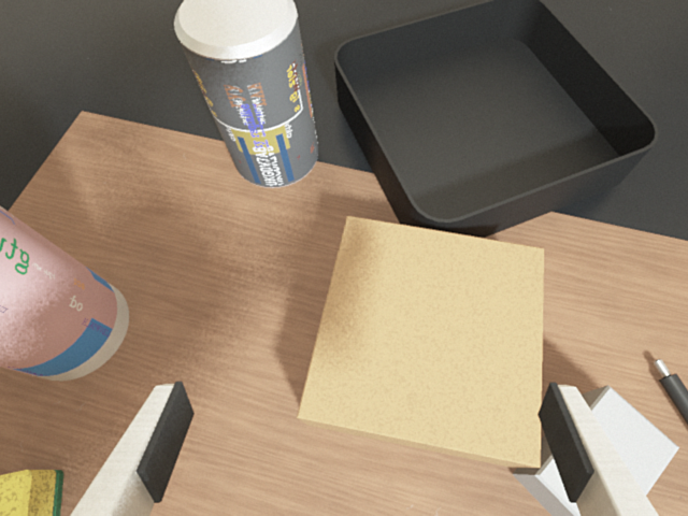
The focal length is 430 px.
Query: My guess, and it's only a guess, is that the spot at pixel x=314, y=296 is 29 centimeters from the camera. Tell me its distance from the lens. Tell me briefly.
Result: Looks like 29.3 centimeters.
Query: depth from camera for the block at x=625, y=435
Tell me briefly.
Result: I'd say 20.8 centimeters.
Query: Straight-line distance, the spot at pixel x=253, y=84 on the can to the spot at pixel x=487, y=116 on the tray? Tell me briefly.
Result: The distance is about 20.1 centimeters.
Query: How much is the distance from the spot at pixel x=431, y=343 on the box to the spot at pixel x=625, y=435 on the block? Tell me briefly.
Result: Close to 10.5 centimeters.
